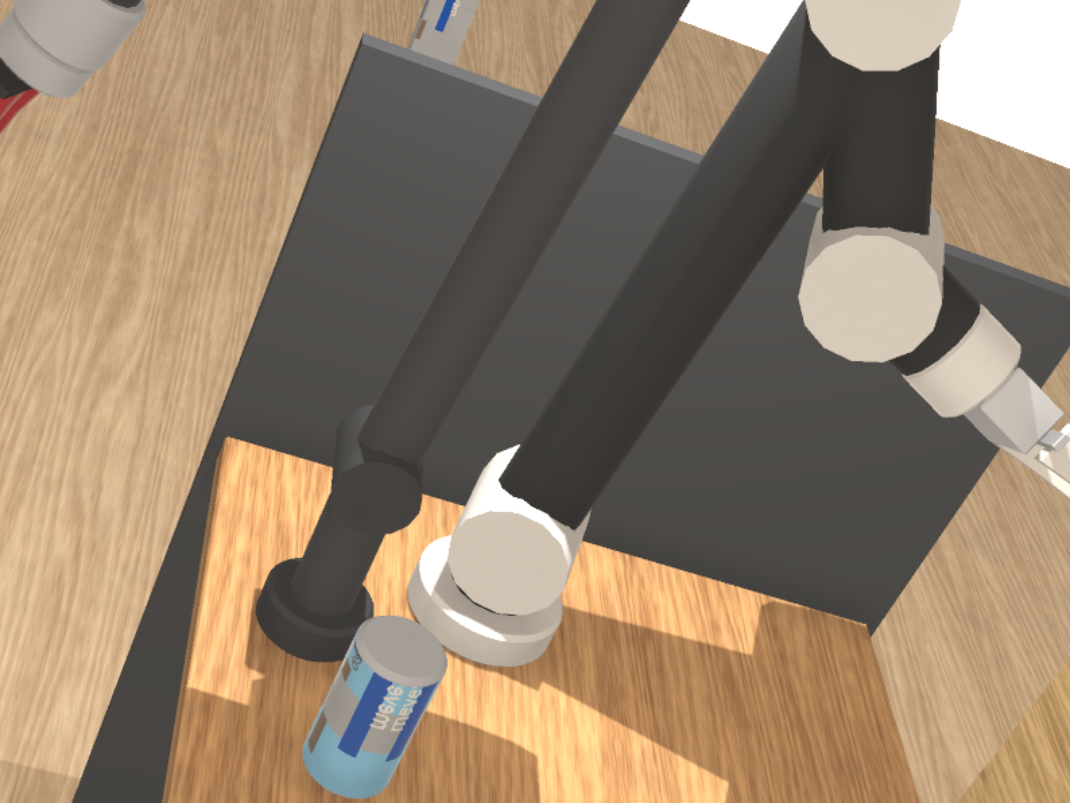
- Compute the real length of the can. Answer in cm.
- That's around 13.3 cm.
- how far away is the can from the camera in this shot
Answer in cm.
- Looks like 119.9 cm.
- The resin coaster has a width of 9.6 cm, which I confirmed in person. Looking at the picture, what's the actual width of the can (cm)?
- 6.3 cm or so.
